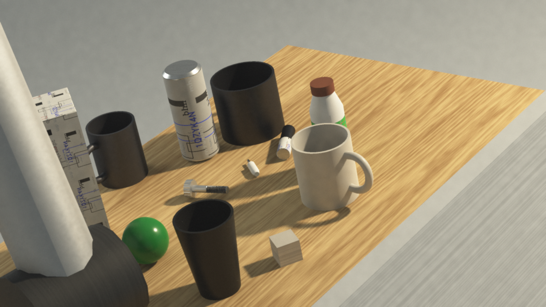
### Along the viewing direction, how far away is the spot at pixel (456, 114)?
1.69 metres

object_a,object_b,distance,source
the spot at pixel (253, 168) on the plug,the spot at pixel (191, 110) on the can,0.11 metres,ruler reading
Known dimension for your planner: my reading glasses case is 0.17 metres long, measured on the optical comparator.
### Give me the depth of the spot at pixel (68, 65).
3.78 metres

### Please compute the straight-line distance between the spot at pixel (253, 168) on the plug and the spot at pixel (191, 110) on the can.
0.11 metres

